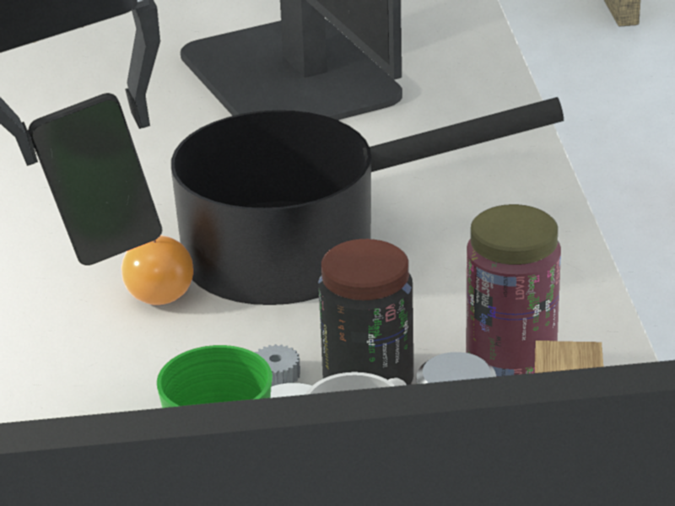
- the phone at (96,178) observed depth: 1.34 m
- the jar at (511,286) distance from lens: 1.33 m
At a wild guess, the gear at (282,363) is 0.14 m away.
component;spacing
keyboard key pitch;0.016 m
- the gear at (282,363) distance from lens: 1.44 m
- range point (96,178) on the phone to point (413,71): 0.62 m
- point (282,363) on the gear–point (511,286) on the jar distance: 0.21 m
